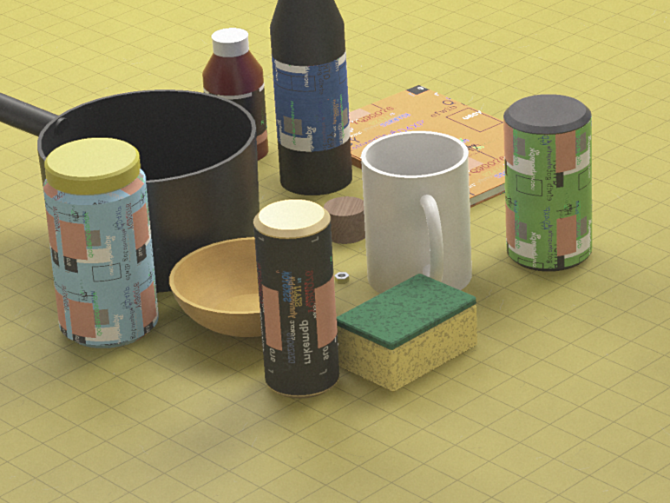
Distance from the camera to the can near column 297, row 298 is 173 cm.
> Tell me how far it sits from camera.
Measured from the camera, the can near column 297, row 298 is 173 cm away.
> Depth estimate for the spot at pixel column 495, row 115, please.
The spot at pixel column 495, row 115 is at a depth of 217 cm.
